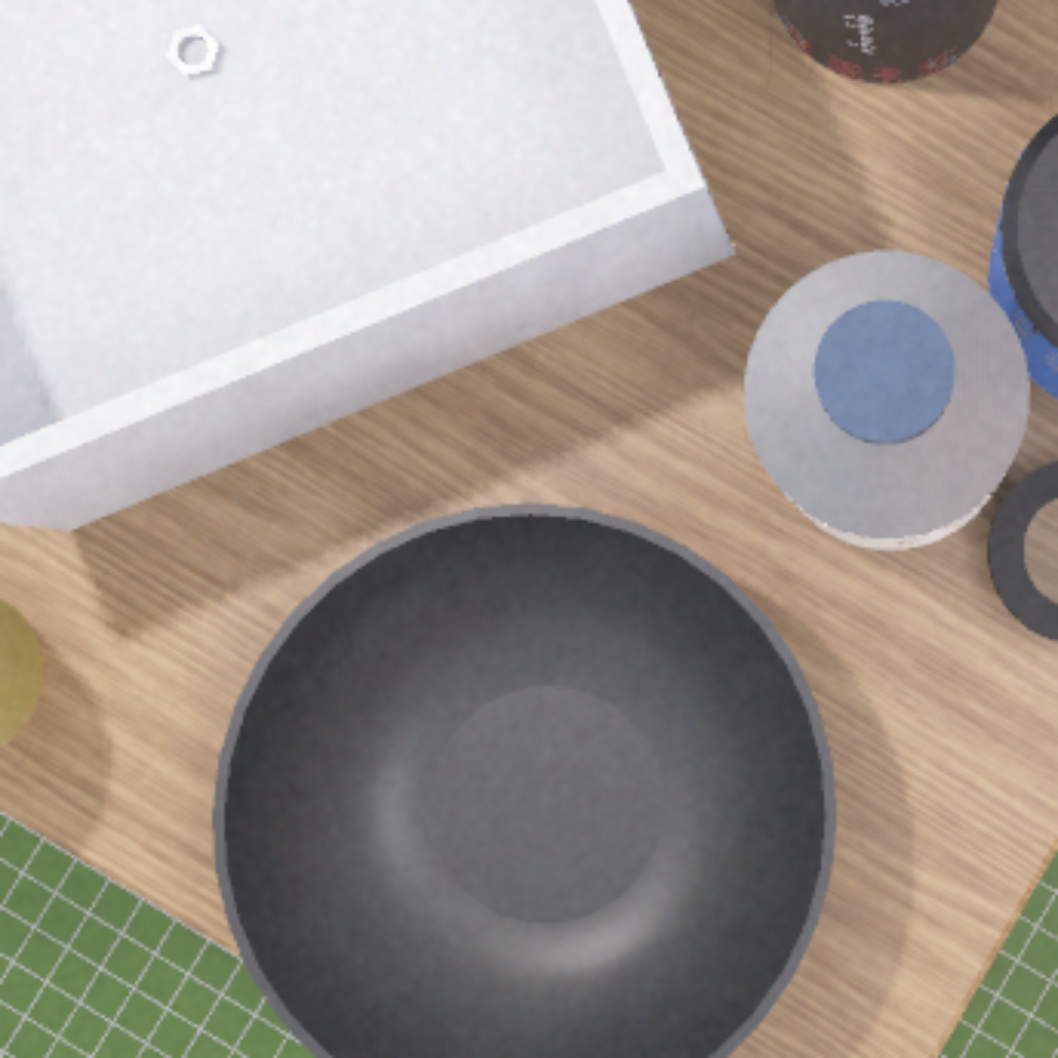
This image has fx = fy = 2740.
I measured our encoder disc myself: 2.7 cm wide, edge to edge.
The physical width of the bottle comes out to 6.6 cm.
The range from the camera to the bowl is 74.9 cm.
